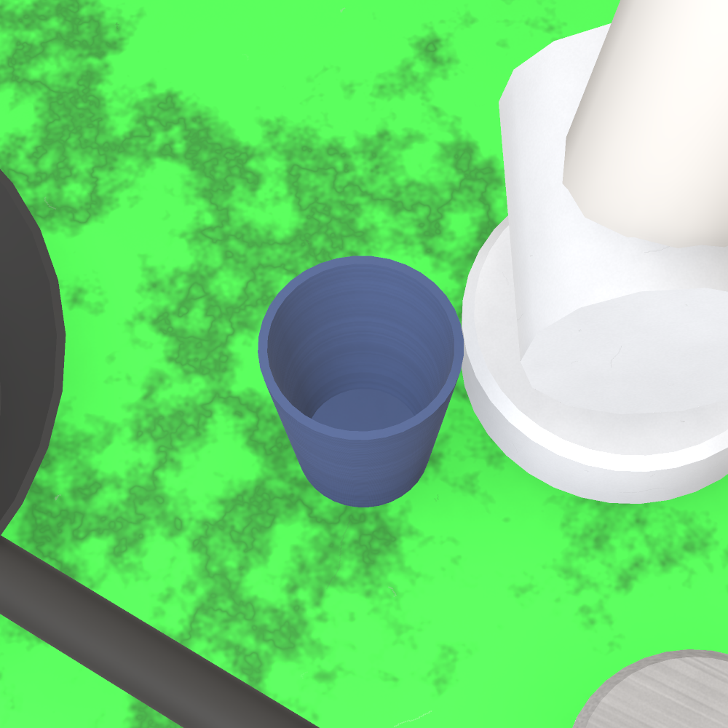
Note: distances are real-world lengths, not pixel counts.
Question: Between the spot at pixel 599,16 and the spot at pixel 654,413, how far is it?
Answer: roughly 18.4 cm

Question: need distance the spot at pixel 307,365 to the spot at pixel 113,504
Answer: roughly 8.3 cm

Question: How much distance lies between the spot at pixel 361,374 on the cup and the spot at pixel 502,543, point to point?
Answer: roughly 7.6 cm

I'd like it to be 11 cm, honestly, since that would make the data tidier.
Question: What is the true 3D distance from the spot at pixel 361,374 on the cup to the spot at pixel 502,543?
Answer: roughly 7.6 cm

